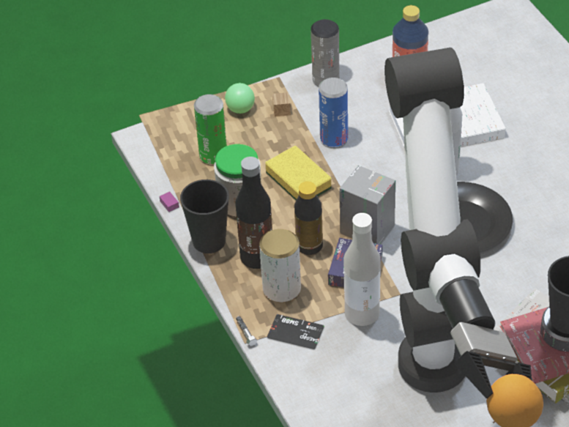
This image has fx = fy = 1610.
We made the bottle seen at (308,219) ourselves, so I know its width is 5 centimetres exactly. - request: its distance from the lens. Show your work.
True size ≈ 5.0 cm, as given
Edge pixels: (294, 218), (321, 217)
Apparent size = √((321 − 294)² + (218 − 217)²) = 27 px
Distance from the camera = focal length × true size ÷ apparent size = 1610 × 5.0 ÷ 27 = 298.1 cm
